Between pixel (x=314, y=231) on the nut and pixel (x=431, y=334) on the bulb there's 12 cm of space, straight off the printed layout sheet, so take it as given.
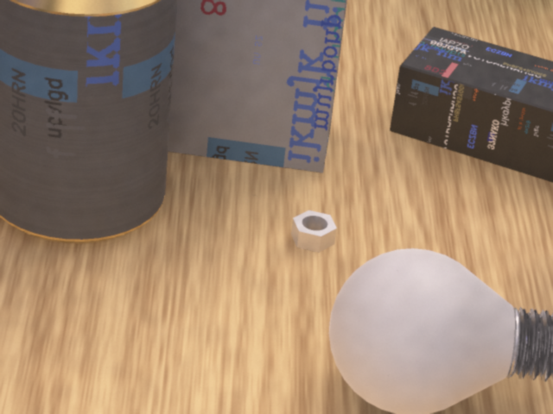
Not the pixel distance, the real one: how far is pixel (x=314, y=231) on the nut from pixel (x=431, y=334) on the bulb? 12 cm
